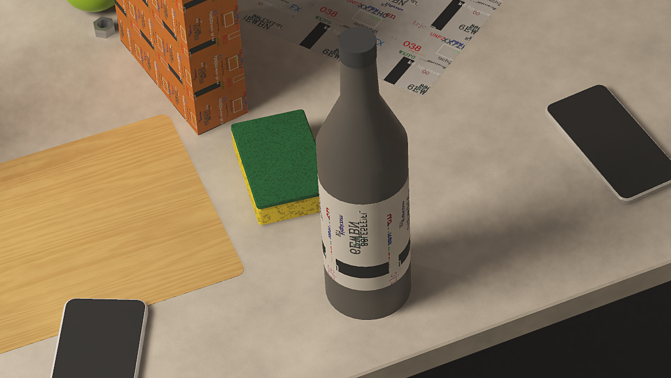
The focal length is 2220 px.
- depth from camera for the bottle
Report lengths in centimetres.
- 181 centimeters
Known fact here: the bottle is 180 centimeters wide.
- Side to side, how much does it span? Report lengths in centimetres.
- 180 centimeters can't be right. It looks like about 7 centimeters.
